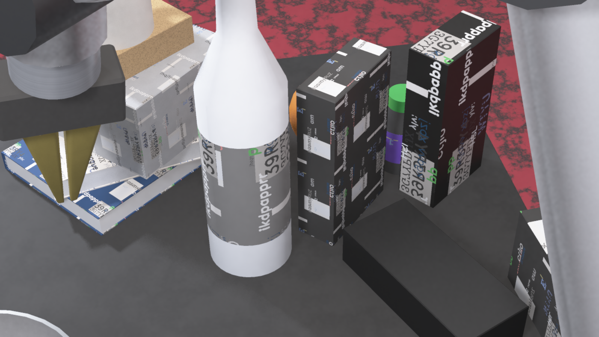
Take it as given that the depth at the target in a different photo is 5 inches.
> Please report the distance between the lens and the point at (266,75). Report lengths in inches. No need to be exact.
29 inches
